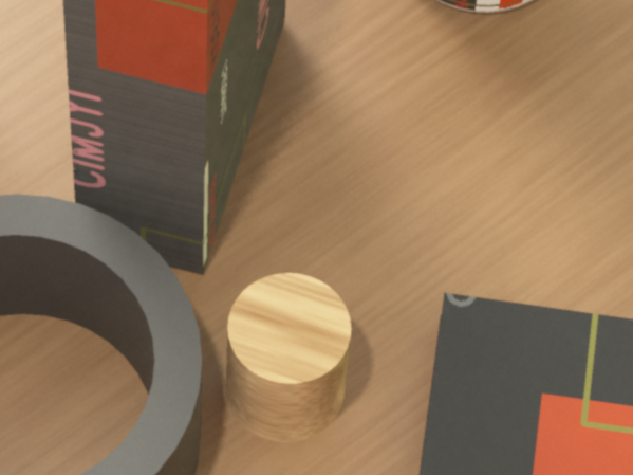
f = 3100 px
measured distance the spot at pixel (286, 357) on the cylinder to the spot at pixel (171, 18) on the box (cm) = 11.2
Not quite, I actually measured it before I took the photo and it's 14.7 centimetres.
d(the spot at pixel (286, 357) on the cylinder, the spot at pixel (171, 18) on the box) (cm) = 14.7
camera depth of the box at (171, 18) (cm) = 101.6
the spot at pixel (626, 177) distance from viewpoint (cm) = 119.9
